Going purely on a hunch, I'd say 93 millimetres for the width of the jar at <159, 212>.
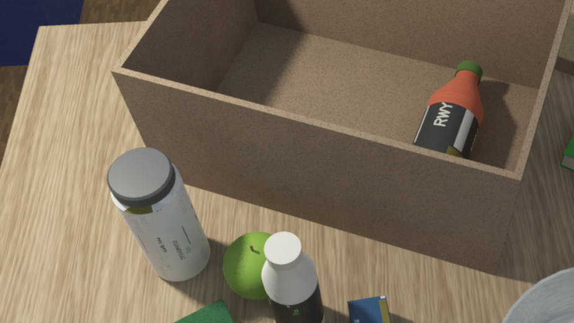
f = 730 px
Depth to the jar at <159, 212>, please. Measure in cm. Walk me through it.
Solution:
Physical size ~ 5.8 cm
Edge pixels: (130, 229), (190, 199)
Apparent size = sqrt((190 - 130)**2 + (229 - 199)**2) = 67 px
Depth = focal length * physical size / apparent size = 730 * 5.8 / 67 = 63.2 cm
